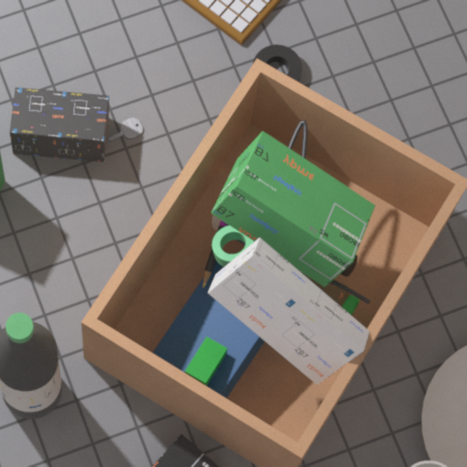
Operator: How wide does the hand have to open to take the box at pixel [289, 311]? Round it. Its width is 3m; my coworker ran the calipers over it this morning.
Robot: 3m can't be right. It looks like about 0.1m.
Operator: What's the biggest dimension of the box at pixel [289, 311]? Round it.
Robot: 0.2m.
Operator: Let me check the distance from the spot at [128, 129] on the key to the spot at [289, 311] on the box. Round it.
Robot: 0.4m.
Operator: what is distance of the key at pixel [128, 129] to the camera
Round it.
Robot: 2.3m.
